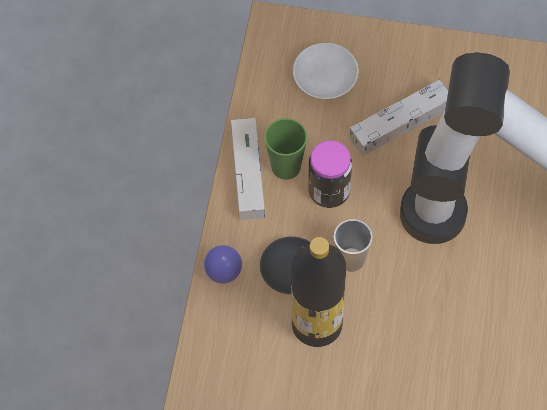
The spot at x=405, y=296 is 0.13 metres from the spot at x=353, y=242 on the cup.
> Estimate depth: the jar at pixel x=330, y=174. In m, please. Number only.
2.87
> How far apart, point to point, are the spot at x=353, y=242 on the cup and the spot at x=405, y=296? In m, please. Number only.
0.13
